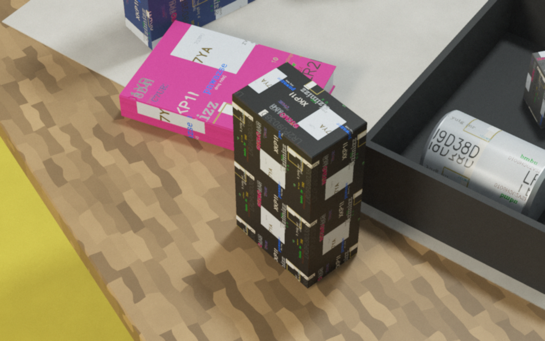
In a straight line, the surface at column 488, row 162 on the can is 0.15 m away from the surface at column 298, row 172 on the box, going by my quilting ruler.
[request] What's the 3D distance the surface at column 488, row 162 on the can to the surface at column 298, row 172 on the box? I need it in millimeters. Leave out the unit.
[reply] 150
